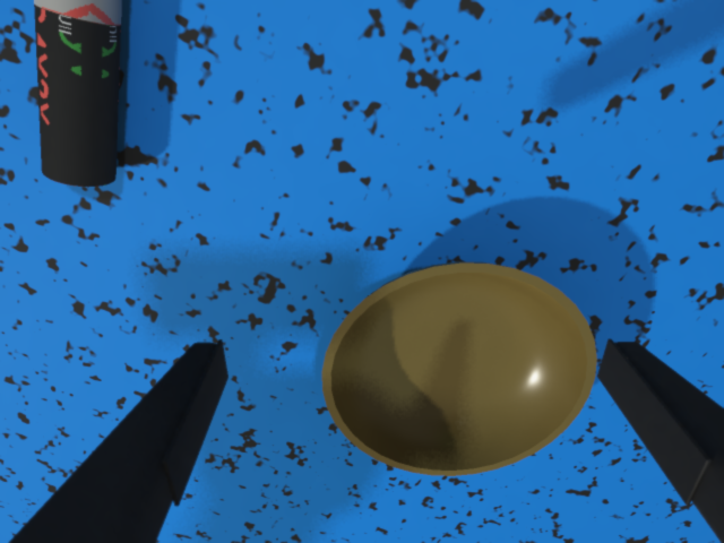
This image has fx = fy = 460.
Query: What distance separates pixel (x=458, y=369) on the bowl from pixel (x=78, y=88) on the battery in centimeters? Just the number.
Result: 14.5
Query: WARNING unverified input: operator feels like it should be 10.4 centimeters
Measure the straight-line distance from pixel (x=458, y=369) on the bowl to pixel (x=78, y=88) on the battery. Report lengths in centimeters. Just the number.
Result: 14.5
